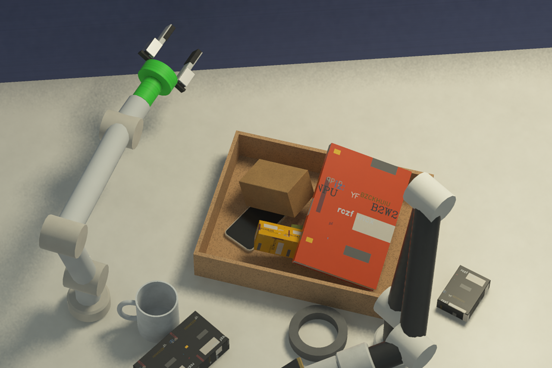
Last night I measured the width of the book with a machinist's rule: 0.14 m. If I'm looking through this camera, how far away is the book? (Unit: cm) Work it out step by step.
True span = 14.0 cm (from the question)
Endpoints: (310, 203), (393, 230)
Span in the image = √((393 − 310)² + (230 − 203)²) = 87 px
Focal length ≈ 2190 px
Depth = focal length × true span / span in the image = 2190 × 14.0 / 87 = 352.4 cm
